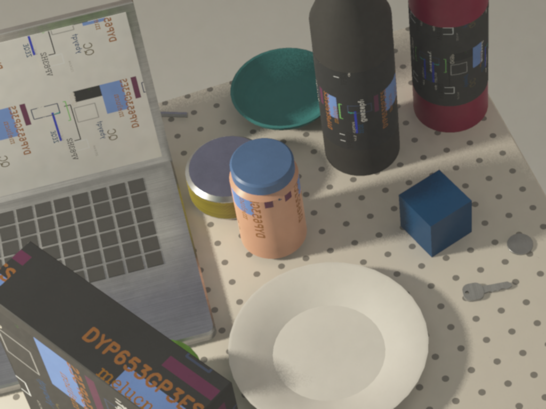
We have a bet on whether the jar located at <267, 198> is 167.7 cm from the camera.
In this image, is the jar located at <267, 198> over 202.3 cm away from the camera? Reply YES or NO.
NO
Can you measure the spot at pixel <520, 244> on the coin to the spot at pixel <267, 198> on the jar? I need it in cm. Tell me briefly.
roughly 24.8 cm
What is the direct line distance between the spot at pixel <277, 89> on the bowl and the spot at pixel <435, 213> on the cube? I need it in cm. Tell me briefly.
approx 26.3 cm
